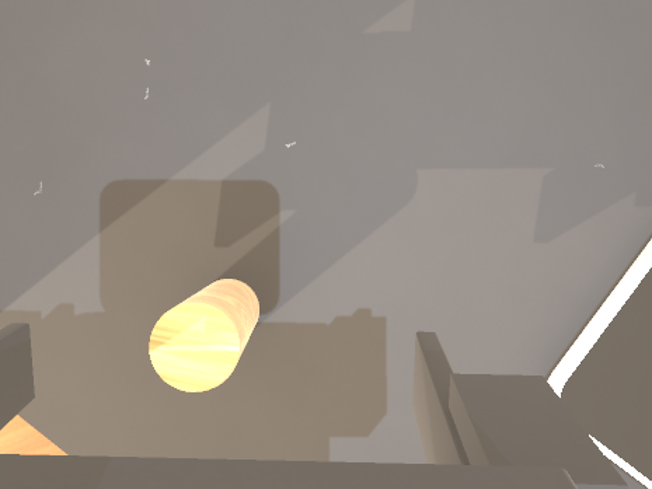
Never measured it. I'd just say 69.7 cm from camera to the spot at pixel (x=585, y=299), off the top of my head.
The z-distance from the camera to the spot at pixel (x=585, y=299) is 19.7 cm.
